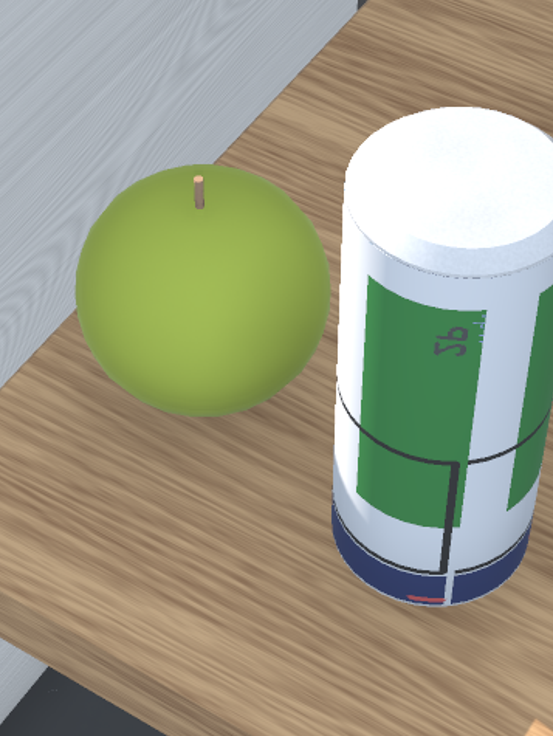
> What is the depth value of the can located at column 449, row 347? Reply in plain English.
The can located at column 449, row 347 is at a depth of 42.3 centimetres.
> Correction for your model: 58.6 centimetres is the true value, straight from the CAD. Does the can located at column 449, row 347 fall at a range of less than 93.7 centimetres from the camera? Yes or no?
Yes.
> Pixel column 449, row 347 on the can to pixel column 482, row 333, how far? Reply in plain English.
From pixel column 449, row 347 on the can to pixel column 482, row 333 it is 1.1 centimetres.
